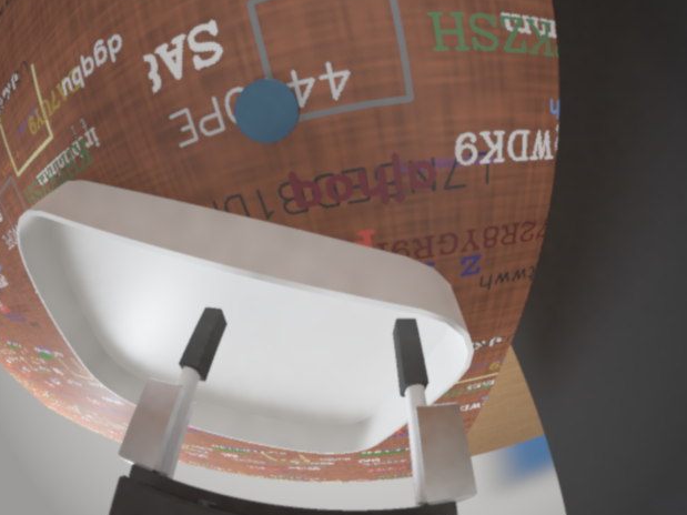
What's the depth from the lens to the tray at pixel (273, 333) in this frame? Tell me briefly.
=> About 169 mm.
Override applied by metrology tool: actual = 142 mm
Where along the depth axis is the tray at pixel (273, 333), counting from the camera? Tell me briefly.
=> From what you told me, 142 mm.
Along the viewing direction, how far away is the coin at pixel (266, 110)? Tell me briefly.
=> 79 mm from the camera.
